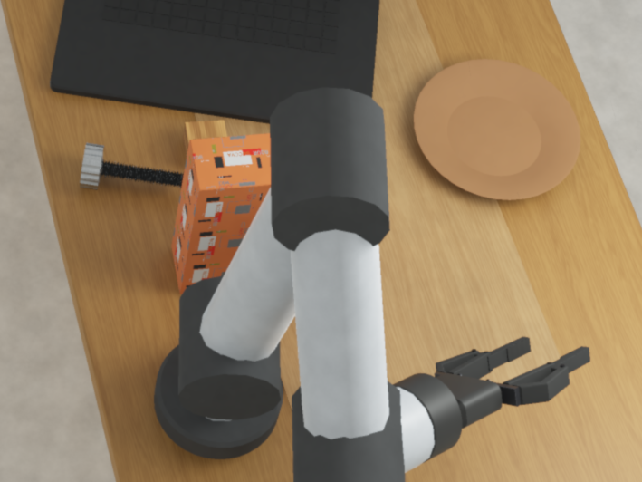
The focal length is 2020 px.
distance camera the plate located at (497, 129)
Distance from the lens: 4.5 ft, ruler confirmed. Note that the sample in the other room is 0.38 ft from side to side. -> 4.5 ft
